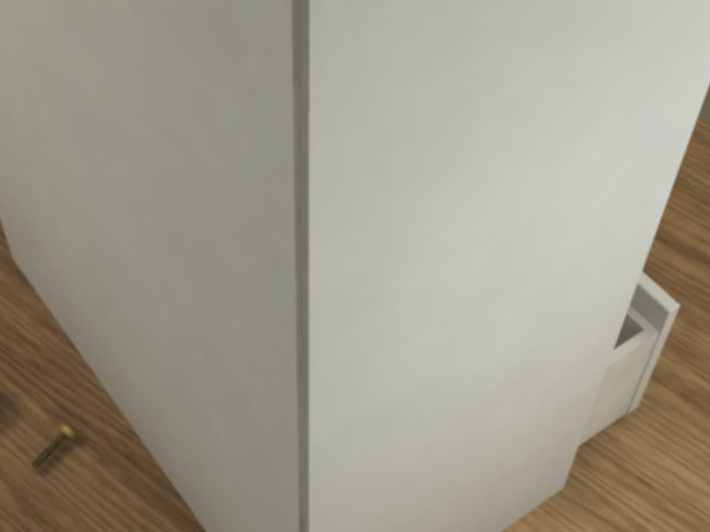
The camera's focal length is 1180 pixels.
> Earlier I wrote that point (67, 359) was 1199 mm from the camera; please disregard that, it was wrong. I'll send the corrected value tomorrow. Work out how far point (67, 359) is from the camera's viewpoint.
~1048 mm
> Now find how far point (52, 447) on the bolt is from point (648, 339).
~495 mm
